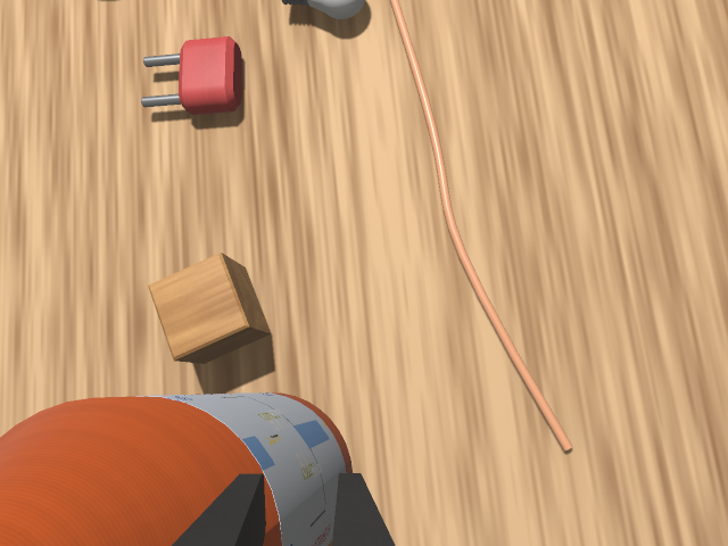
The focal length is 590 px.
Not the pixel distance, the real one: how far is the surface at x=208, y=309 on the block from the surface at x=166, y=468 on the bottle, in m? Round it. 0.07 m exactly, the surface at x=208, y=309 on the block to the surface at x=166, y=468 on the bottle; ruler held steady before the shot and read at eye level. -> 0.07 m.
